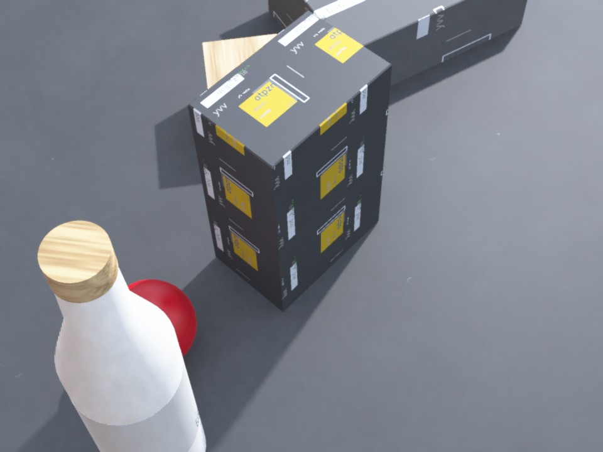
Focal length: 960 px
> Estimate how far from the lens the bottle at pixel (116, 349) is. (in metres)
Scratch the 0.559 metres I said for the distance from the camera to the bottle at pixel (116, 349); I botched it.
0.434 metres
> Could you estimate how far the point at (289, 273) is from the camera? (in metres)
0.603 metres
